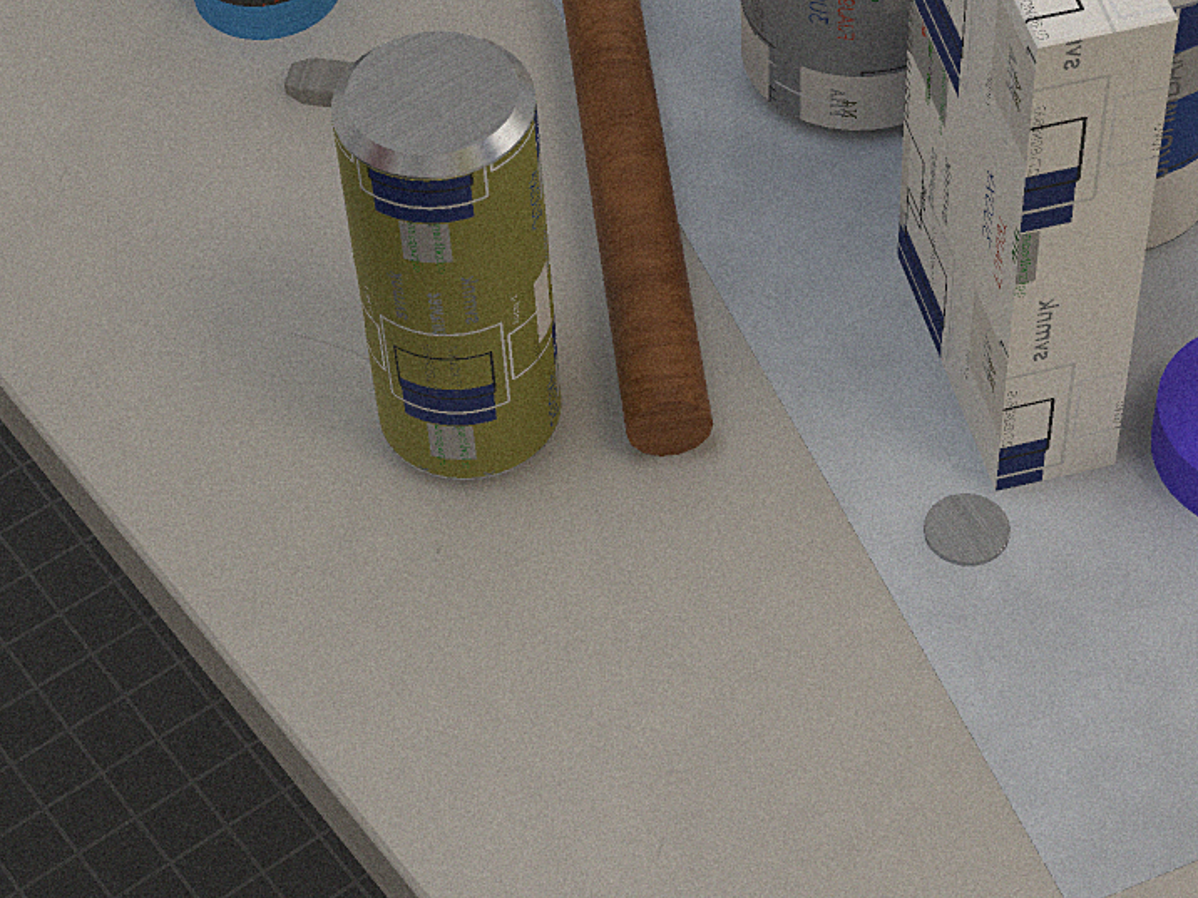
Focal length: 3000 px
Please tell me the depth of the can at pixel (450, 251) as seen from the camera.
around 780 mm

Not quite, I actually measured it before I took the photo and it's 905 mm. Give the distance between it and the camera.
905 mm

